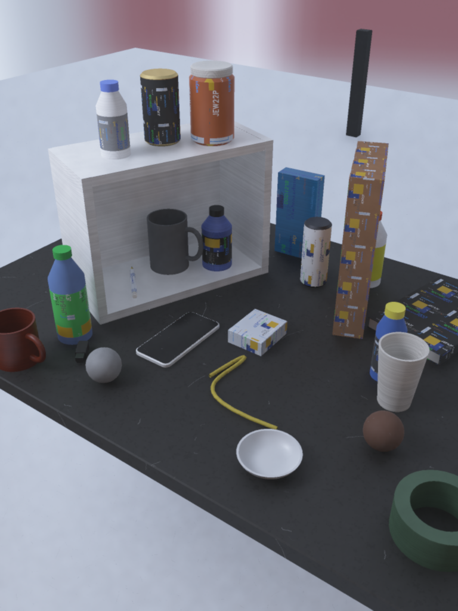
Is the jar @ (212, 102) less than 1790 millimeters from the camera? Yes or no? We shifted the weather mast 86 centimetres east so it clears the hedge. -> yes
